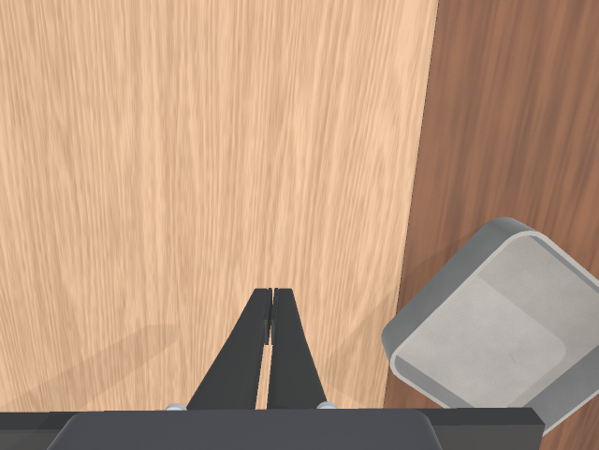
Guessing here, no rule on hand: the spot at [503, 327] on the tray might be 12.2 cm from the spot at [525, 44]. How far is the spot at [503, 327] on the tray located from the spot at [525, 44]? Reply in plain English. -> My estimate is 15.3 cm.
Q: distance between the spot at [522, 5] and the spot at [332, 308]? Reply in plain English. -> Approximately 17.7 cm.
